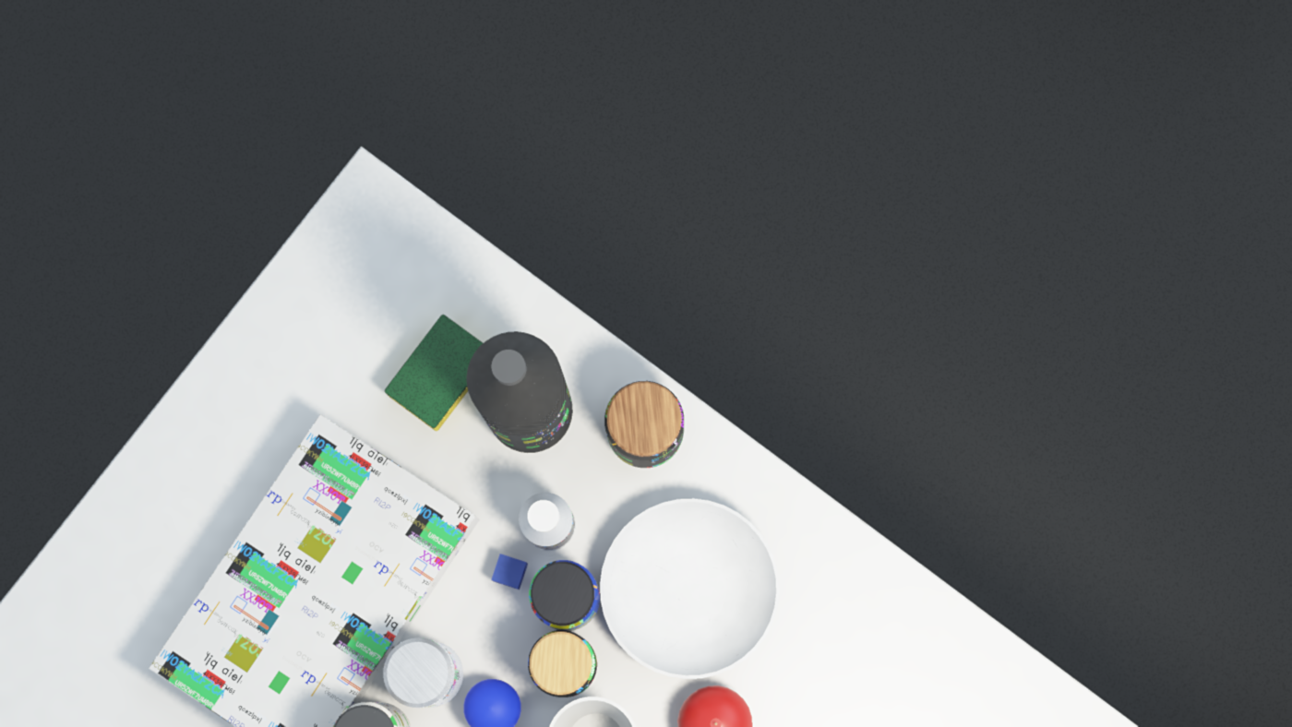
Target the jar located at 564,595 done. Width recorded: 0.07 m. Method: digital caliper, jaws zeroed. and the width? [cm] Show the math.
Actual size ≈ 7.0 cm (from the question)
Answer: 7.0 cm
